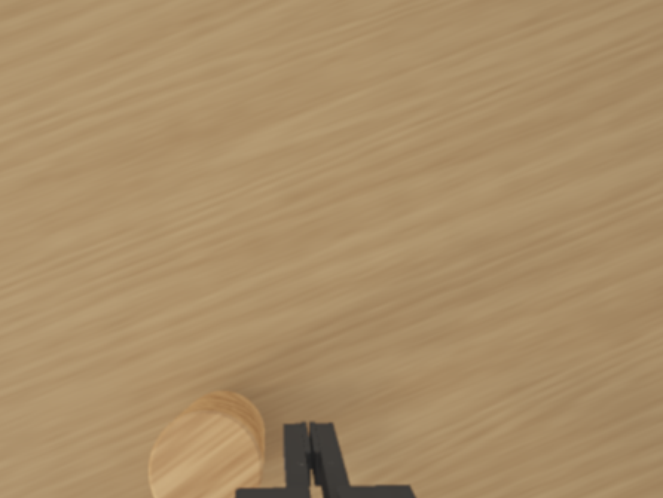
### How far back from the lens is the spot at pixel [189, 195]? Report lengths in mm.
215mm.

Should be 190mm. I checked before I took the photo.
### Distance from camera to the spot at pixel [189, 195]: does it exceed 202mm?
No.

